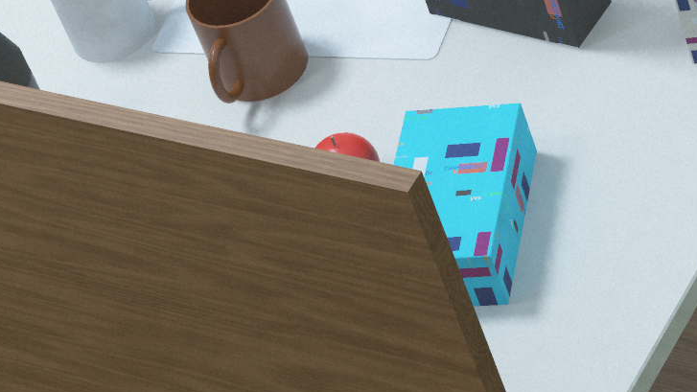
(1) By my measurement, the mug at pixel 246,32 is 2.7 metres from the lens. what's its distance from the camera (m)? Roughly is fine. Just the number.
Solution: 2.7
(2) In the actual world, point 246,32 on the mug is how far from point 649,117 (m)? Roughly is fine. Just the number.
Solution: 0.4
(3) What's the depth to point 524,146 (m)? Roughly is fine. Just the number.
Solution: 2.6
